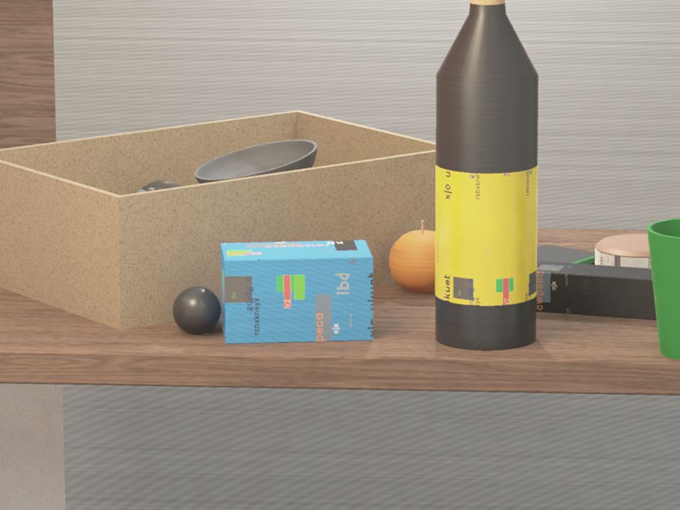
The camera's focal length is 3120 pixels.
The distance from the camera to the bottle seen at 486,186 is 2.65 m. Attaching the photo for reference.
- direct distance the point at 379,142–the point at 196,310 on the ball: 0.4 m
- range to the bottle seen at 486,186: 2.65 m
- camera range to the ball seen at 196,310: 2.72 m
